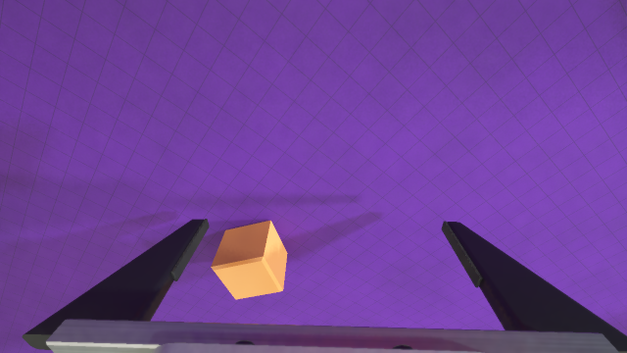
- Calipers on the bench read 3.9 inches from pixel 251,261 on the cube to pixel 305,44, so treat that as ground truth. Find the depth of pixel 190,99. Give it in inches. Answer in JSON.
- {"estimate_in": 4.4}
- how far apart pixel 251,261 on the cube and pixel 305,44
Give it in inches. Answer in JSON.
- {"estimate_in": 3.9}
